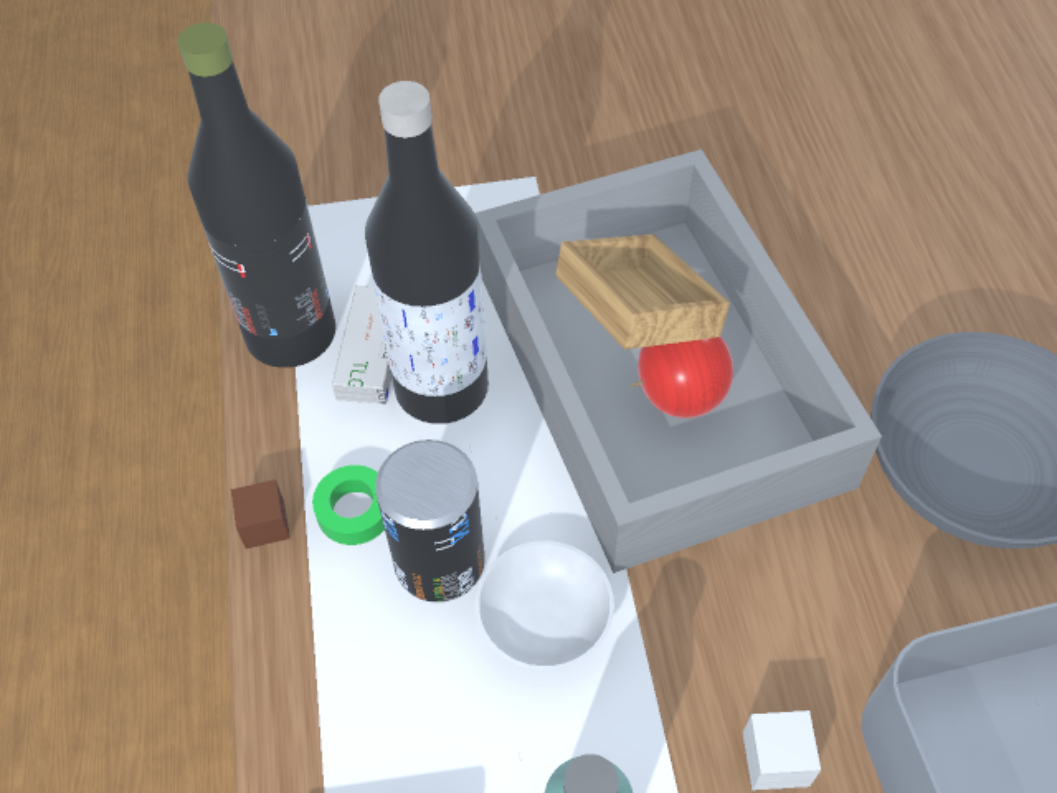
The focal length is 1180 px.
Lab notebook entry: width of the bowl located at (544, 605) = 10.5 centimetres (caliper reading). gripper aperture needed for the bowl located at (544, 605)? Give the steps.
True size: about 10.5 cm (given)
No estimate is needed, so the answer is 10.5 cm.
